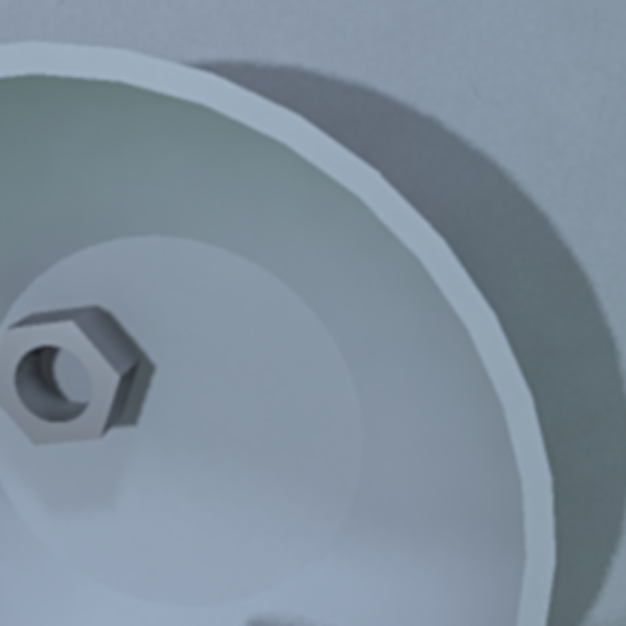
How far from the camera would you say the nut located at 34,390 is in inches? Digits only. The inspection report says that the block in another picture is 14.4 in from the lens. 6.1
